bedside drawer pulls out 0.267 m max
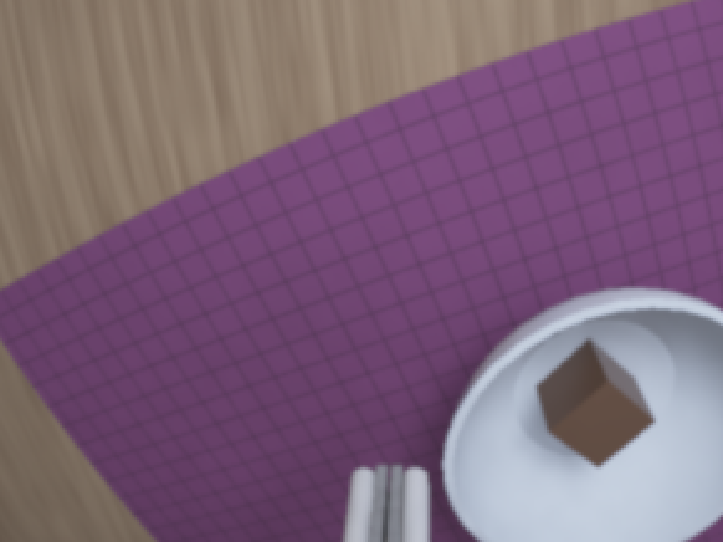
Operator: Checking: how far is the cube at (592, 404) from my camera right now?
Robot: 0.195 m
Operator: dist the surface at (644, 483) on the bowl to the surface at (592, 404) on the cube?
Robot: 0.066 m
